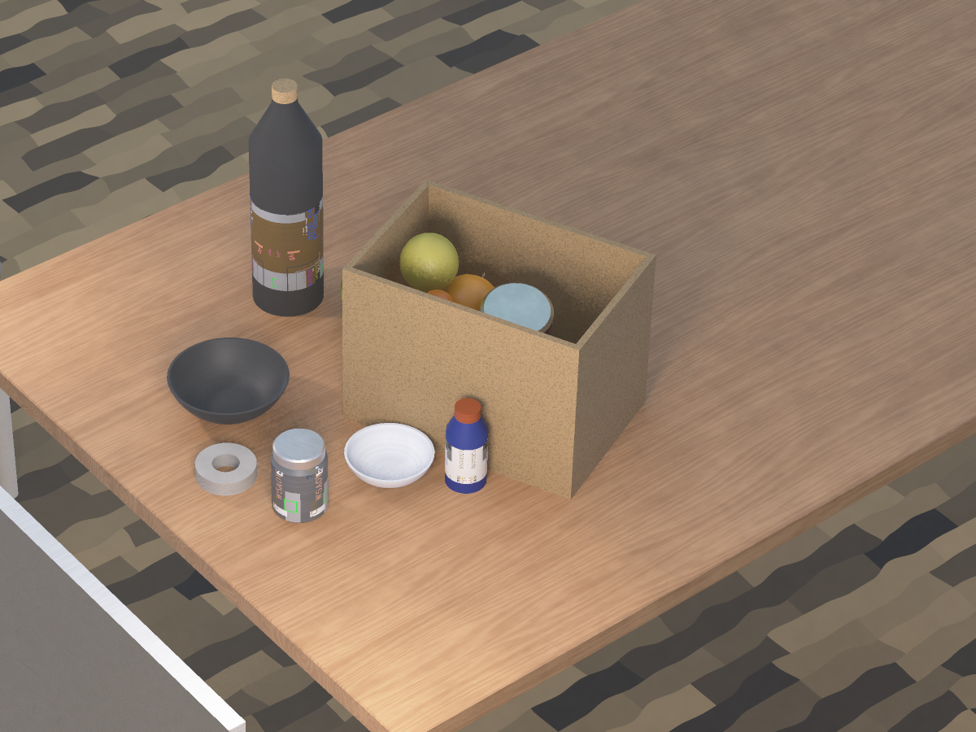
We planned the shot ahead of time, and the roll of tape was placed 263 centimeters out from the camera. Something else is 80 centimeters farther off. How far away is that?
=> 343 centimeters
